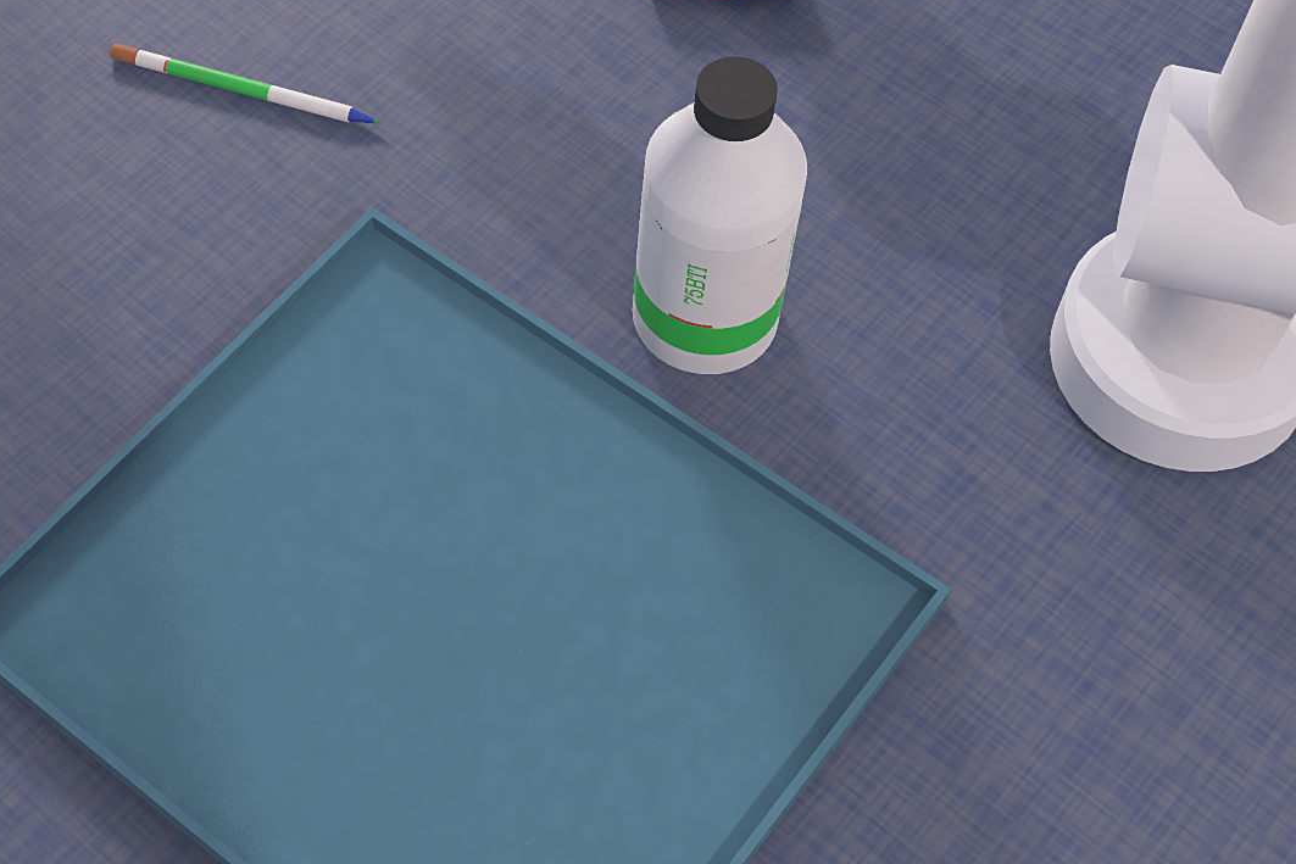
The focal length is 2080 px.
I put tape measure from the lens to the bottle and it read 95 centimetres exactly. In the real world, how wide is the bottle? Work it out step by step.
Distance ~ 95.0 cm (given)
Endpoints: (641, 207), (797, 222)
Size in pixels = sqrt((797 - 641)**2 + (222 - 207)**2) = 157 px
Actual size = distance * size in pixels / focal length = 95.0 * 157 / 2080 = 7.2 cm
